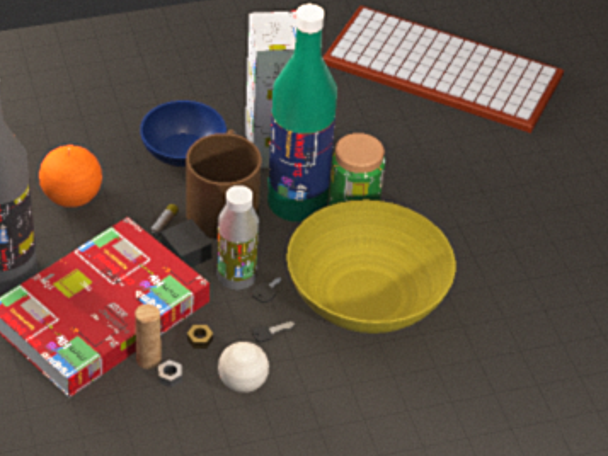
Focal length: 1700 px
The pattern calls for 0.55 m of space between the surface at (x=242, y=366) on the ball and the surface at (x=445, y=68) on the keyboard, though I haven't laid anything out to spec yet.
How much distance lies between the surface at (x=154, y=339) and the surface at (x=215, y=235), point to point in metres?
About 0.22 m.
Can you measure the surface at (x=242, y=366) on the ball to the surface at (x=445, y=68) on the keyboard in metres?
About 0.62 m.
